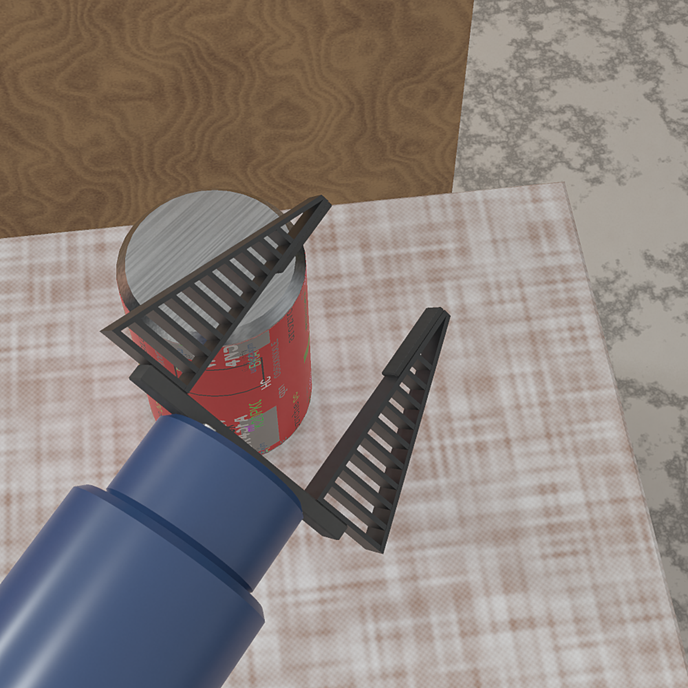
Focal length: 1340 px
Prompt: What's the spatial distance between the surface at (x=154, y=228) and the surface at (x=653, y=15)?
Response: About 1173 millimetres

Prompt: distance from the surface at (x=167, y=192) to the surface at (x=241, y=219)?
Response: About 553 millimetres

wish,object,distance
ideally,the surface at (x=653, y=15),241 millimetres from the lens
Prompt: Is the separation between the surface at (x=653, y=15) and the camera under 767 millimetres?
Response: No

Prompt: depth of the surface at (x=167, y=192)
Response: About 1069 millimetres

